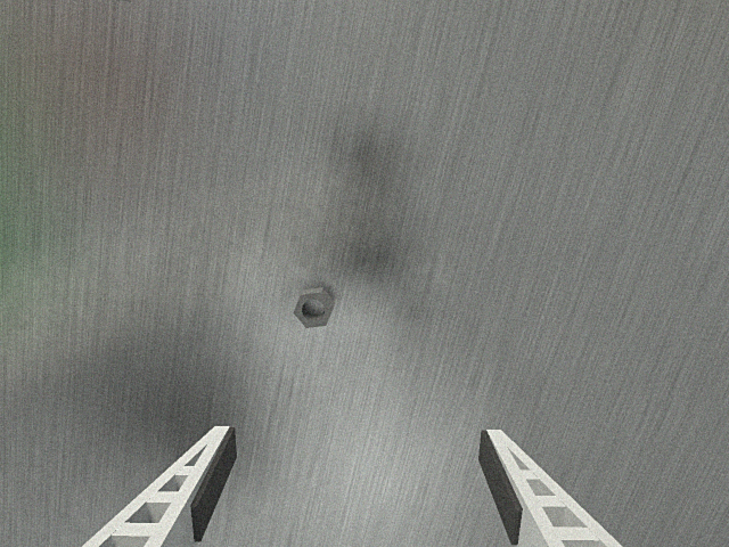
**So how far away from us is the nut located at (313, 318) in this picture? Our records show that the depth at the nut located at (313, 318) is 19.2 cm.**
19.2 cm

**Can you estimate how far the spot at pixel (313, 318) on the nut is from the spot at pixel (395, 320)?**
3.8 cm

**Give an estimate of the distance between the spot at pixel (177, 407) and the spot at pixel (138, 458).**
3.7 cm

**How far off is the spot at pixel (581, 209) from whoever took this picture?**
18.4 cm

